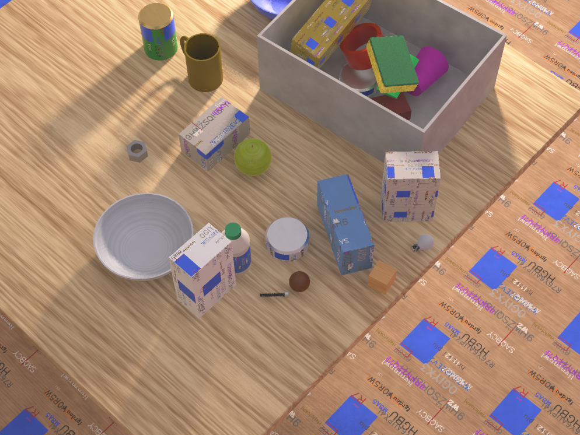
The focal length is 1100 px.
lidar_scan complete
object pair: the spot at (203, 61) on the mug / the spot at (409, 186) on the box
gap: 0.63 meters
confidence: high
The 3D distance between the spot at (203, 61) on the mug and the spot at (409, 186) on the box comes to 0.63 meters.
